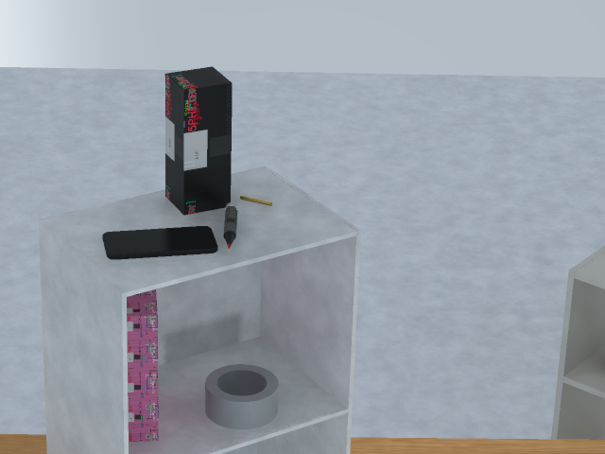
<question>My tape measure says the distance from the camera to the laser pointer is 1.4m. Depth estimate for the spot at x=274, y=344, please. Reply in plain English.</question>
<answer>Around 3.02m.</answer>
